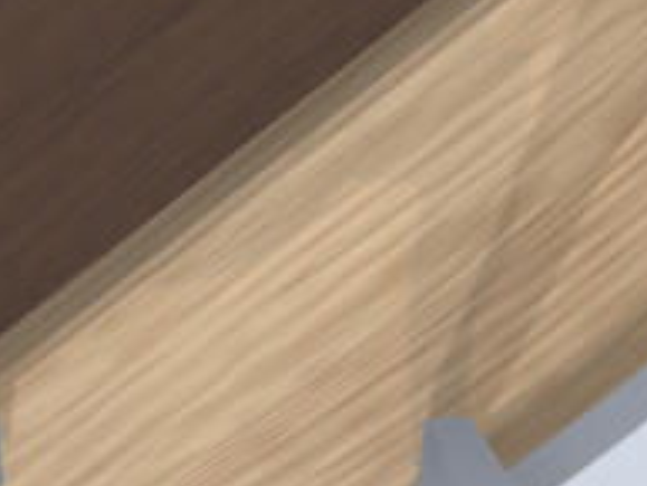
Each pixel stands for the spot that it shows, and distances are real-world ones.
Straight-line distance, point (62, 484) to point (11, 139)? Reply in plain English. The straight-line distance between point (62, 484) and point (11, 139) is 89 centimetres.
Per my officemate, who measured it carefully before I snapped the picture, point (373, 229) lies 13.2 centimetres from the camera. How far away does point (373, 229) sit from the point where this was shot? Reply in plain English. Point (373, 229) has a depth from the camera of 13.2 centimetres.
